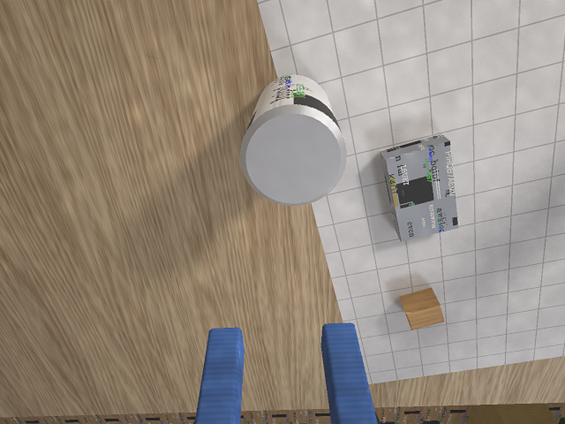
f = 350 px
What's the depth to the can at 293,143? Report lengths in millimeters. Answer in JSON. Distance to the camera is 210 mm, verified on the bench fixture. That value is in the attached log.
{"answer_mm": 210}
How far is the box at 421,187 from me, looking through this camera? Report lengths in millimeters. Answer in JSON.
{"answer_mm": 331}
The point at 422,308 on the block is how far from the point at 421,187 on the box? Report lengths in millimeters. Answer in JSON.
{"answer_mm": 149}
